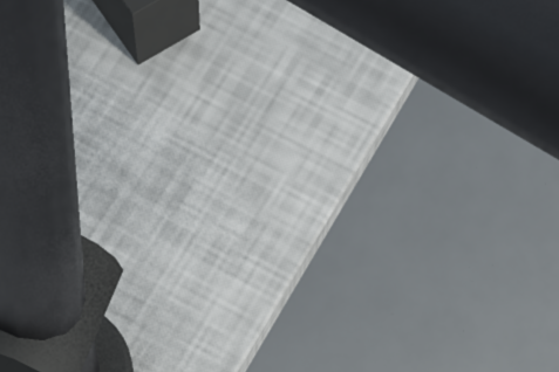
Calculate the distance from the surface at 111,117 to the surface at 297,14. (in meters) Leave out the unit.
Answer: 0.149
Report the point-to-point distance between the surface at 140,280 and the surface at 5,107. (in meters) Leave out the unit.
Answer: 0.505
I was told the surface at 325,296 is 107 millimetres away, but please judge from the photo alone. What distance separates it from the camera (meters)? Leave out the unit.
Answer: 2.084
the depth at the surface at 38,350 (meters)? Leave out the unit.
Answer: 1.136
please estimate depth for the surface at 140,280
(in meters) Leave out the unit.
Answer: 1.345
